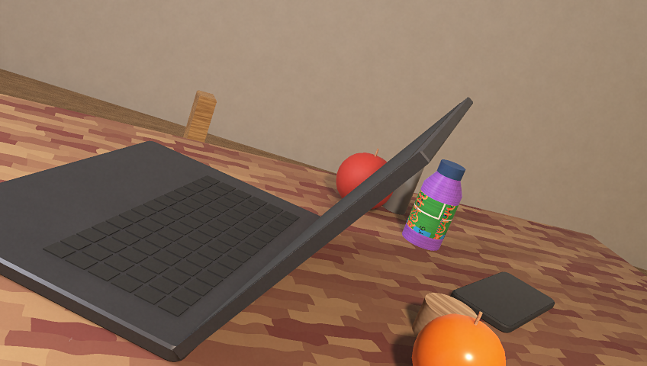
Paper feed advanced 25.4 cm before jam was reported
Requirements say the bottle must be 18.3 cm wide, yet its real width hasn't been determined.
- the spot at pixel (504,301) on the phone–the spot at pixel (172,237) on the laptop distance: 35 cm
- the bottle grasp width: 4.7 cm
